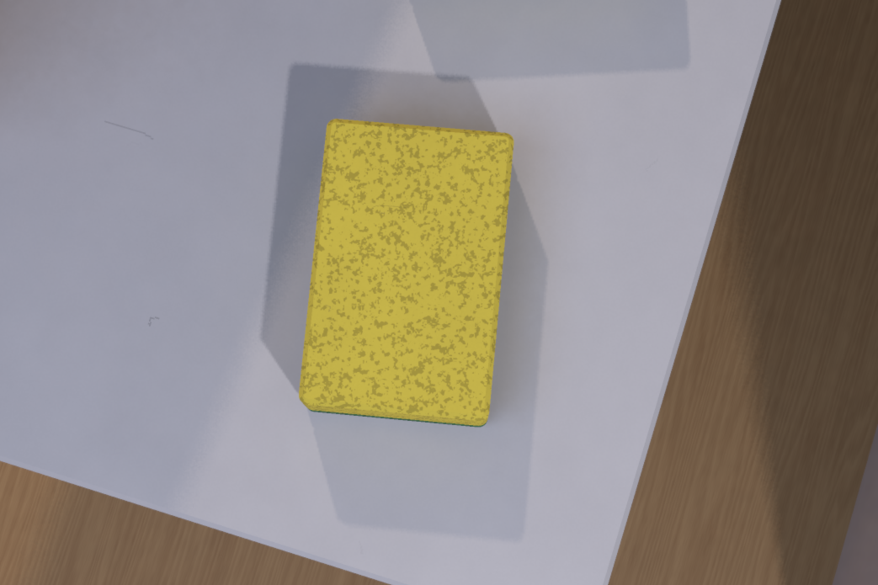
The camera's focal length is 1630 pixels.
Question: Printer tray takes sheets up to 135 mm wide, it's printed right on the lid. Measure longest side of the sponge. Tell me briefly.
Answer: The span of the sponge along its longest direction is 110 mm.

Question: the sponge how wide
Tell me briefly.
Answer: The span of the sponge from edge to edge is 70 mm.

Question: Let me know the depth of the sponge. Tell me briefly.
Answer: In camera coordinates, the sponge has a depth of 604 mm.

